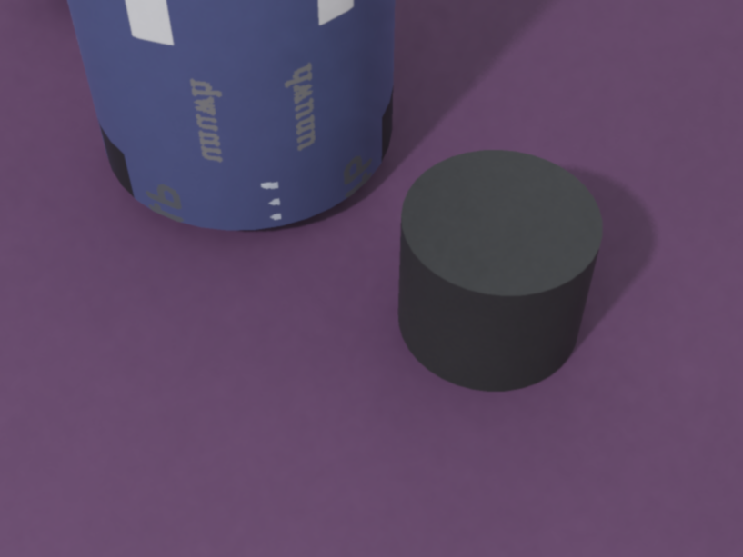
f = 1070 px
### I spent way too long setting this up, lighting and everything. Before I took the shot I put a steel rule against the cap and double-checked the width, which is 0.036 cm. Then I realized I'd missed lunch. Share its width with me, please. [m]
About 0.036m, going by the photo. Is 0.036 cm a typo?

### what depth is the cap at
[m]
0.195m

